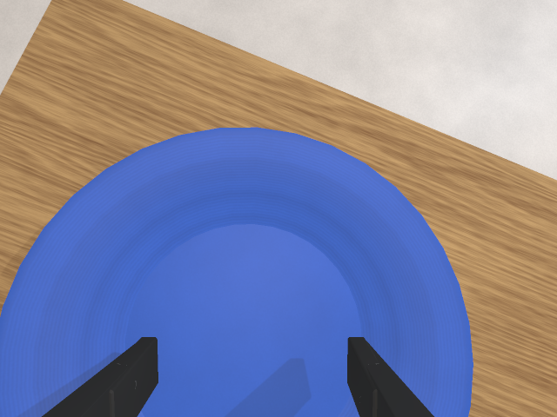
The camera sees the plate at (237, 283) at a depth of 13 cm.
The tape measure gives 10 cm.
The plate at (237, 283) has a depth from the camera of 10 cm.
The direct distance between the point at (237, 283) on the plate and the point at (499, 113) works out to 13 cm.
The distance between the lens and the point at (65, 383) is 9 cm.
